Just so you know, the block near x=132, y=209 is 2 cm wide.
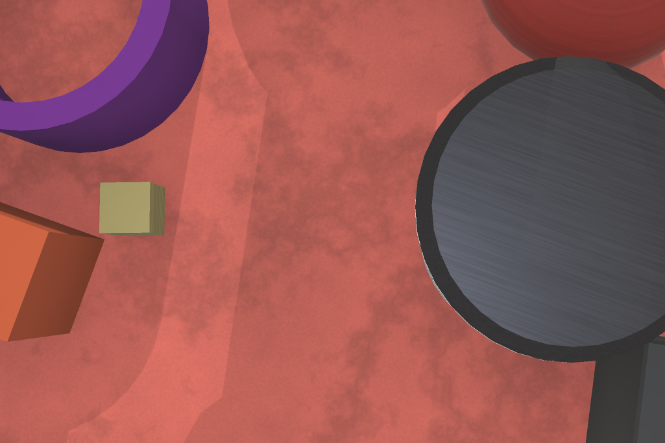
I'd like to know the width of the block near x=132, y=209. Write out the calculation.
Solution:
Physical span = 2.0 cm (from the question)
So the width is 2.0 cm.
